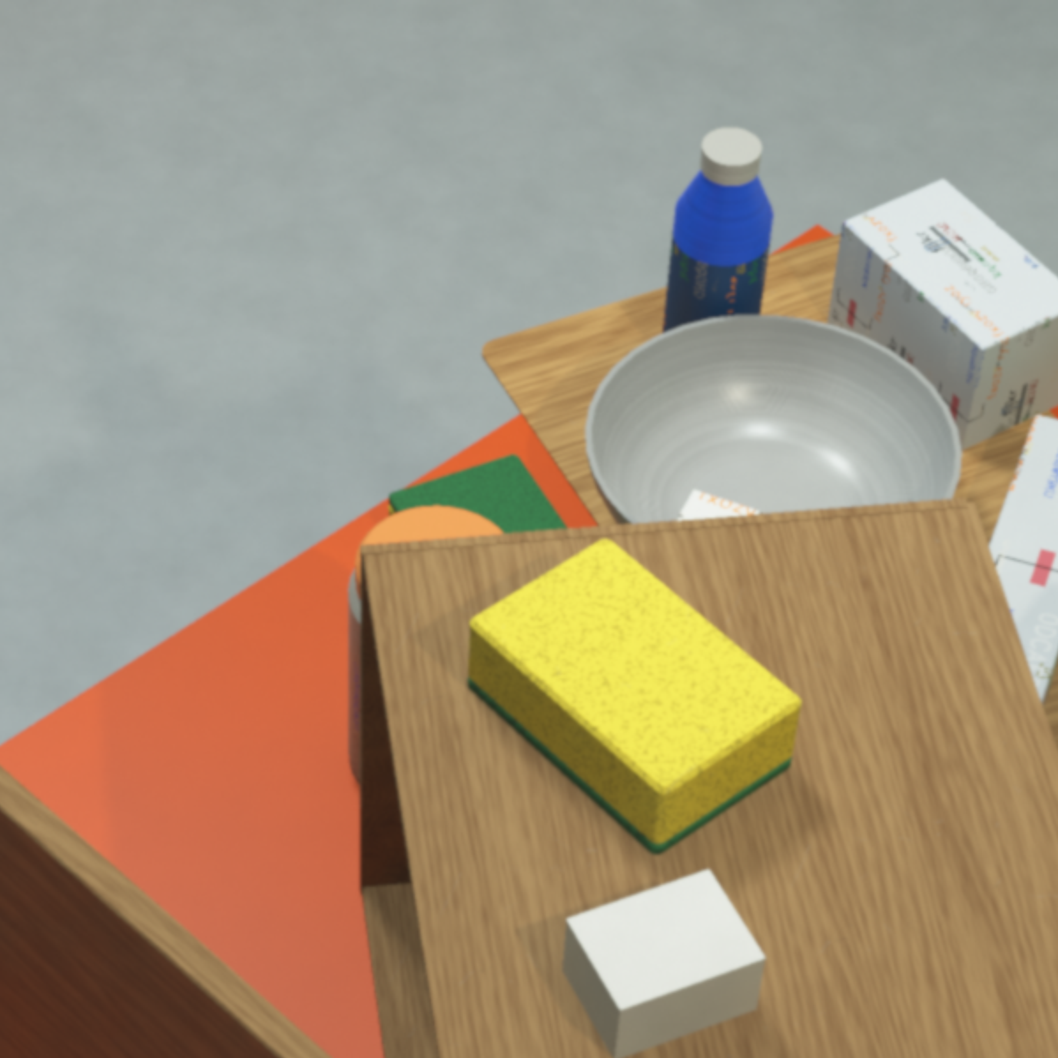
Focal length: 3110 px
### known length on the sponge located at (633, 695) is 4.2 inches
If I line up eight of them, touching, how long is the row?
Going by the figure you gave, it's 33.6 inches.

